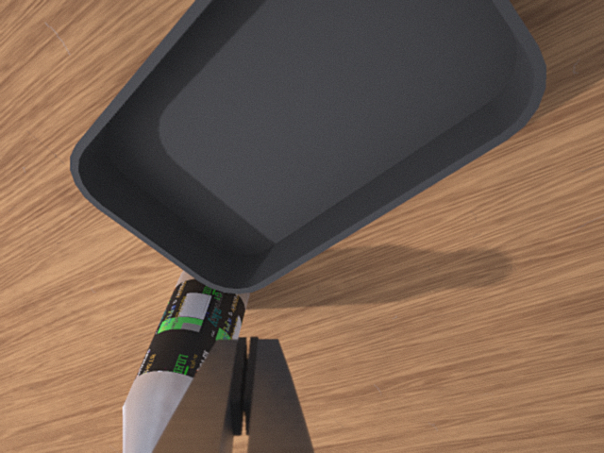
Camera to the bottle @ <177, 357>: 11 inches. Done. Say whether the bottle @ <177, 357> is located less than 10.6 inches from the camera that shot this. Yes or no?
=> No
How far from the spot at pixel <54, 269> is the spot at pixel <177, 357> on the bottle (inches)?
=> The 3D distance between the spot at pixel <177, 357> on the bottle and the spot at pixel <54, 269> comes to 6.1 inches.
